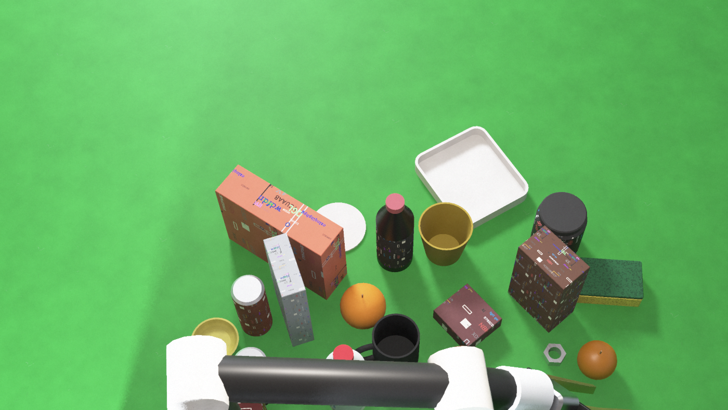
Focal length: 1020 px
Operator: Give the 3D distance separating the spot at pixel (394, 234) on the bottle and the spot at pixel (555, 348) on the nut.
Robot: 324 millimeters
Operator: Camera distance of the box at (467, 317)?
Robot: The camera is 1675 millimeters from the box at (467, 317).
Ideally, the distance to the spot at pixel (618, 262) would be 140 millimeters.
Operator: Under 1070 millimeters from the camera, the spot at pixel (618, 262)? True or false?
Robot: False.
